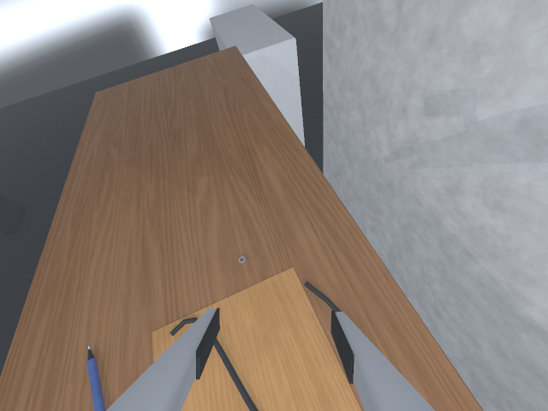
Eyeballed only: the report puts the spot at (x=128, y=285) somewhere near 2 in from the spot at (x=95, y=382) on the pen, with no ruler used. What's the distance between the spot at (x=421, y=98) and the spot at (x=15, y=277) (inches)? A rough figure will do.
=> 97
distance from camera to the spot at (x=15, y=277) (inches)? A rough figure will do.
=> 62
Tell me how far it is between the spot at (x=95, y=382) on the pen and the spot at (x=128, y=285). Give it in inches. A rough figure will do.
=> 5
